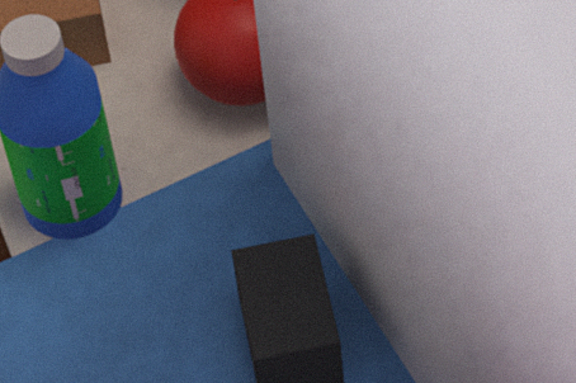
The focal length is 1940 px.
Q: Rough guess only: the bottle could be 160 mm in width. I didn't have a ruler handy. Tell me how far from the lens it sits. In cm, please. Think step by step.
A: True span ≈ 5.4 cm
Opposite edges: (3, 140), (104, 111)
Span in the image = sqrt((104 - 3)^2 + (140 - 111)^2) = 105 px
Depth = focal length * true span / span in the image = 1940 * 5.4 / 105 = 99.8 cm
